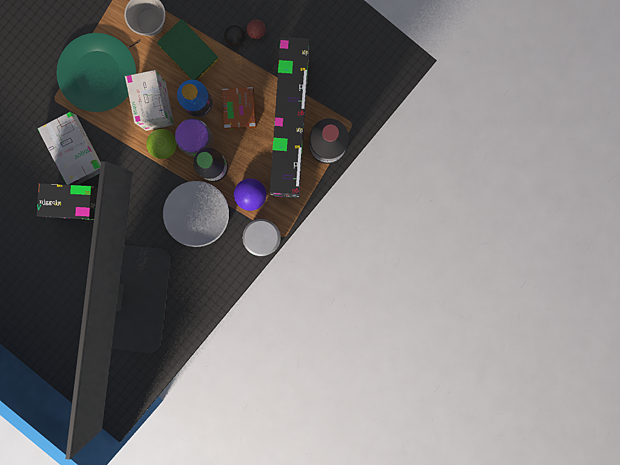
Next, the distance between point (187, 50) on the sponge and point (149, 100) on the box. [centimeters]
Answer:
20
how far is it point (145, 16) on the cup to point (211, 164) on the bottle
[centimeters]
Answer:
42
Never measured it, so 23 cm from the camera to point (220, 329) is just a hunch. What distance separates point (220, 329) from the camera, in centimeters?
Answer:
314
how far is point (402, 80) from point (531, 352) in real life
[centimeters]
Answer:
102
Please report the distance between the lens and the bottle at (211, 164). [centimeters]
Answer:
223
